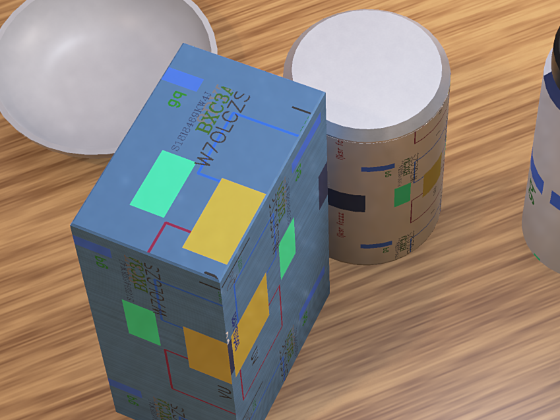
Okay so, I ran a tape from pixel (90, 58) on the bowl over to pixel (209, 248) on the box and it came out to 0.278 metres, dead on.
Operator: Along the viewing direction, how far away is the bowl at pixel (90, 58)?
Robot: Roughly 0.919 metres.
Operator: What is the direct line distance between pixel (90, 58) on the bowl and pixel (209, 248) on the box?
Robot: 0.278 metres.
